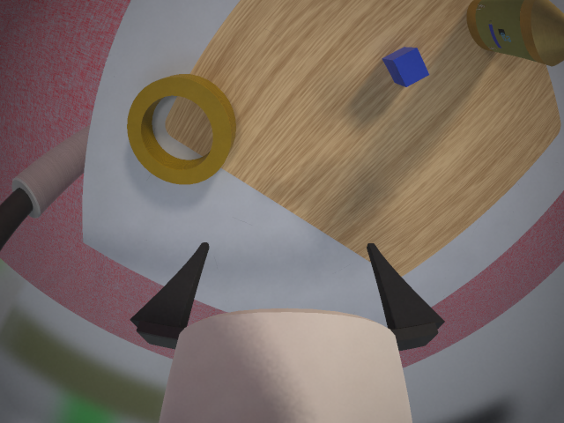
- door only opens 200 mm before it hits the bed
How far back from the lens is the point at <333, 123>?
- 219 mm
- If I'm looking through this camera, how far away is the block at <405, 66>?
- 157 mm
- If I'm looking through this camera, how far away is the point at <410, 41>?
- 162 mm
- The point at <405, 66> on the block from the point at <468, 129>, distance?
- 125 mm
